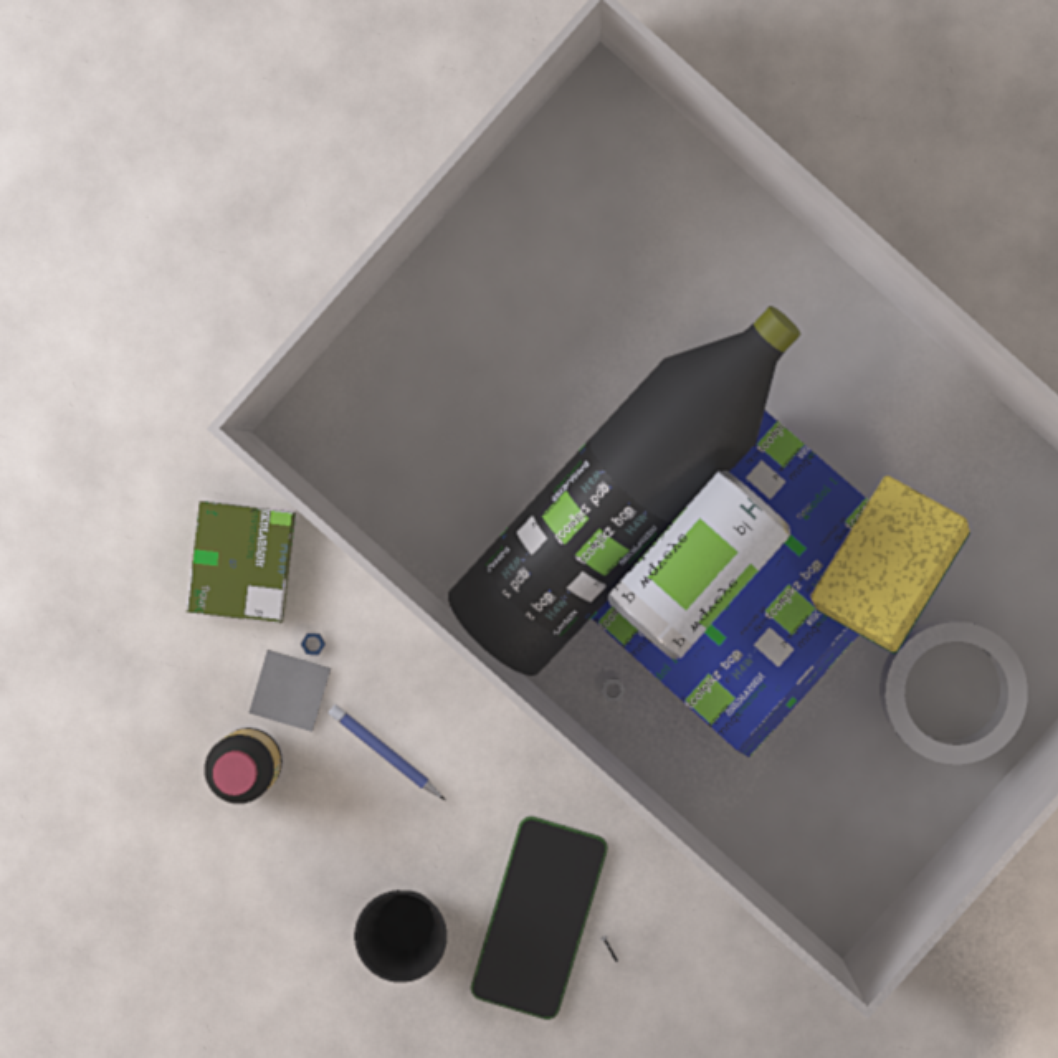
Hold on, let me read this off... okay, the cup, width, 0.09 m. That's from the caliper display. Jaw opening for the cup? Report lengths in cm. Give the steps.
True size = 9.0 cm (your figure)
So the width is 9.0 cm.
